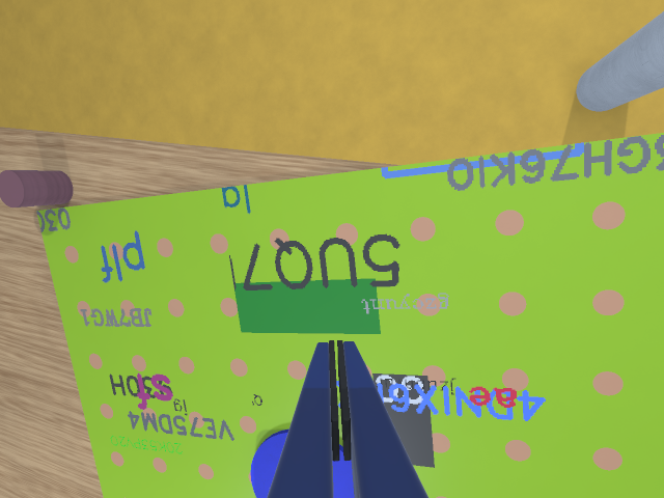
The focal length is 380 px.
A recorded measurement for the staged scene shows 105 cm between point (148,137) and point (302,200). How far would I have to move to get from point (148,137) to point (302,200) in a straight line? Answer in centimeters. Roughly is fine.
105
